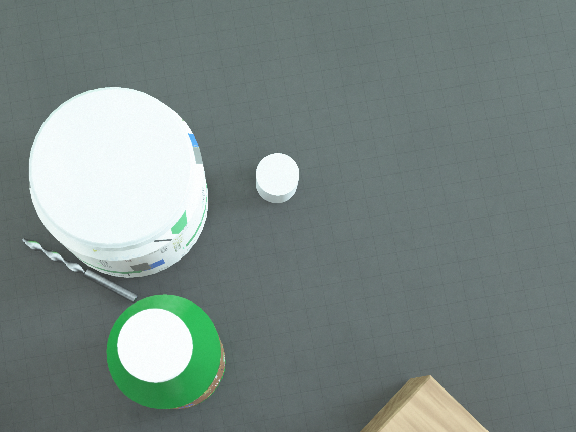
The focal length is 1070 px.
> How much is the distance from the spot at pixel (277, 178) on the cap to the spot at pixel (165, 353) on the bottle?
7.2 in
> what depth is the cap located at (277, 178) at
23.6 in
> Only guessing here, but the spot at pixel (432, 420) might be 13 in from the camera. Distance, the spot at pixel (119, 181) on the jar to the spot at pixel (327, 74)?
6.7 in
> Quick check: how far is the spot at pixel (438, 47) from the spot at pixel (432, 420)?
9 in
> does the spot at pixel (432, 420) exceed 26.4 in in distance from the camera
No
